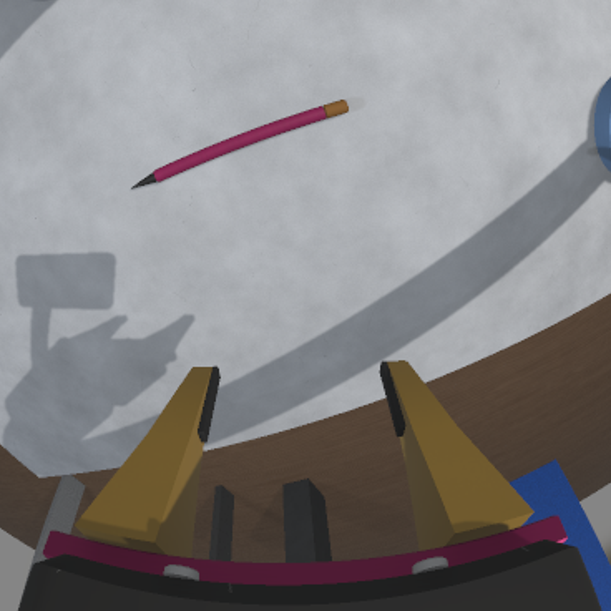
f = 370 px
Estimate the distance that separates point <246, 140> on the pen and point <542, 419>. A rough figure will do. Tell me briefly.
A straight line from point <246, 140> on the pen to point <542, 419> would be 230 cm long.
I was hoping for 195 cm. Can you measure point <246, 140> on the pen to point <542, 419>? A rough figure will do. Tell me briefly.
Straight-line distance, point <246, 140> on the pen to point <542, 419>: 230 cm.
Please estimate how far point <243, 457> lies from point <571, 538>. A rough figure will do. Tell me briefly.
A straight line from point <243, 457> to point <571, 538> would be 222 cm long.
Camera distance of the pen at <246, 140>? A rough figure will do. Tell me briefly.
The z-distance from the camera to the pen at <246, 140> is 19 cm.
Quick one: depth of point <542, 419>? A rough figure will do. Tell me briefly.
The range from the camera to point <542, 419> is 181 cm.
